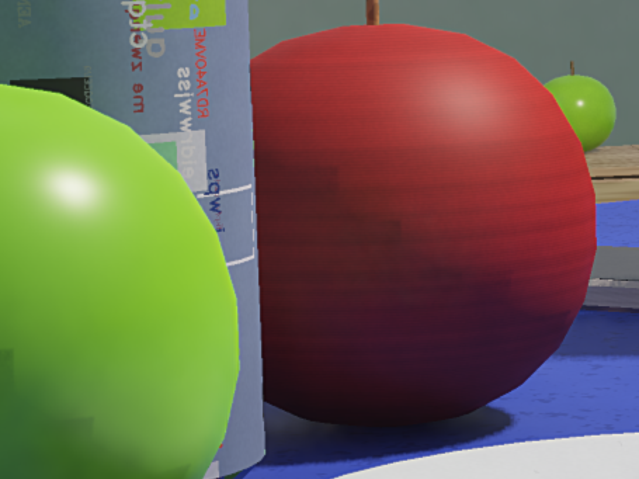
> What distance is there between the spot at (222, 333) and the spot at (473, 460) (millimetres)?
58
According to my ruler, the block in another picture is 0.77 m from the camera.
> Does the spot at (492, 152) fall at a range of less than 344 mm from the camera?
no
